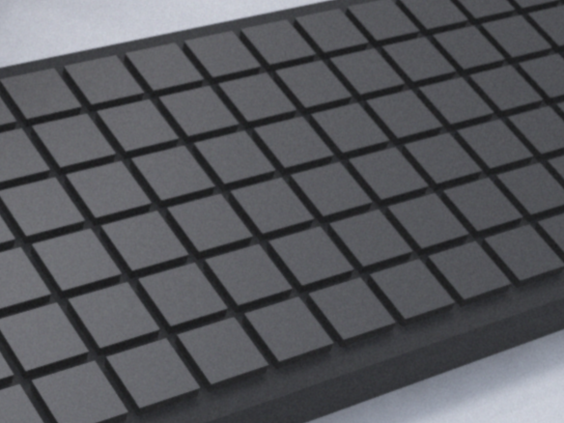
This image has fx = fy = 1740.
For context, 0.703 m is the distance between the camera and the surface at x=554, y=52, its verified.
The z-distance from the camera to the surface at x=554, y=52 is 0.703 m.
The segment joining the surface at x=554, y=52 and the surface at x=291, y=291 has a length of 0.194 m.
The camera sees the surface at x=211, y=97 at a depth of 0.627 m.
